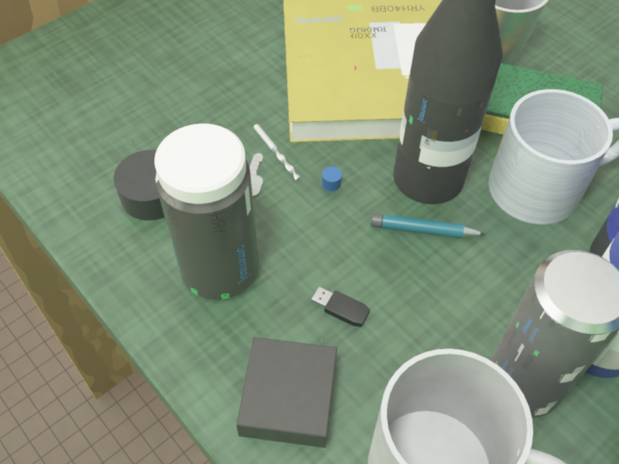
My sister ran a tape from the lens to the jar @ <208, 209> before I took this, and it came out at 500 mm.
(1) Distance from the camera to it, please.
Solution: The depth is 500 mm.
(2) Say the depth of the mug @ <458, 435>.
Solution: The camera is 541 mm from the mug @ <458, 435>.
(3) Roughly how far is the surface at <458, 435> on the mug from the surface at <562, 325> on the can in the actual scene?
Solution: It comes to 149 mm.
